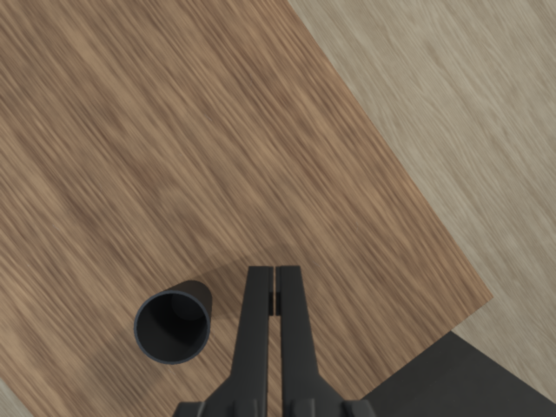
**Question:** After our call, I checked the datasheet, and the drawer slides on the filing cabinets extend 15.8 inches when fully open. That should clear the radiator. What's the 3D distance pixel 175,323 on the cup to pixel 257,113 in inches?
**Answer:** 11.3

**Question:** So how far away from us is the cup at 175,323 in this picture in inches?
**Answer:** 13.5

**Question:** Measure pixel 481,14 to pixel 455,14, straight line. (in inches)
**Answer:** 5.1

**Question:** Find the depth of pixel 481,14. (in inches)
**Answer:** 52.1

